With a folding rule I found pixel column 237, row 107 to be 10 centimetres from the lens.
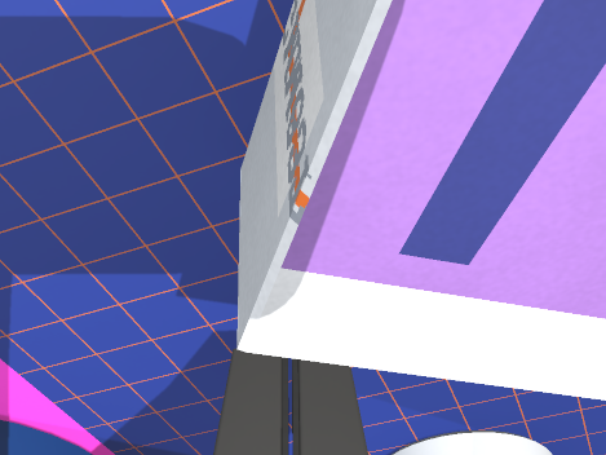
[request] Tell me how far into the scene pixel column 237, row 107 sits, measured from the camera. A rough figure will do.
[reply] 10 centimetres
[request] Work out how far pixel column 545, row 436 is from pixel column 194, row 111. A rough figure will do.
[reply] 11 centimetres
